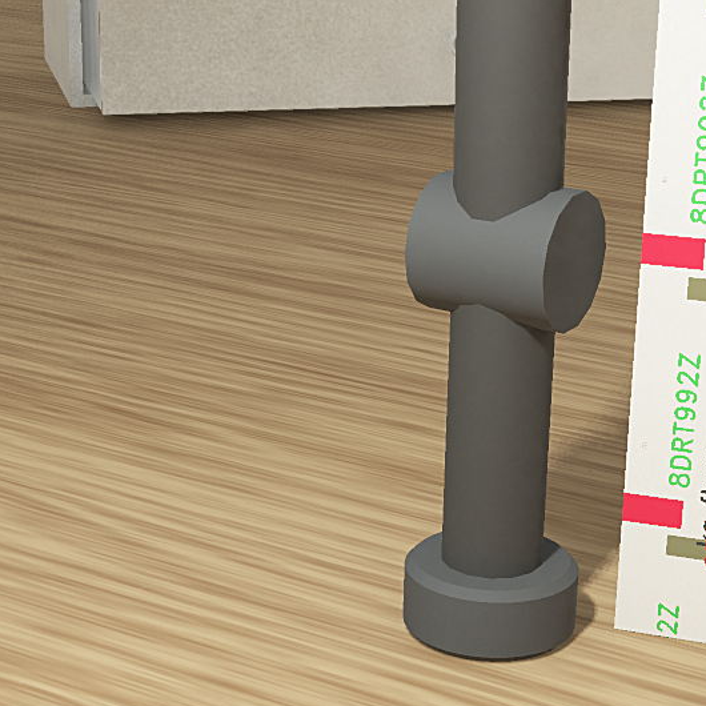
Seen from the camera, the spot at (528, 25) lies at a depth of 78 centimetres.
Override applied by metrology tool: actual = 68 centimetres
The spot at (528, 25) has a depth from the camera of 68 centimetres.
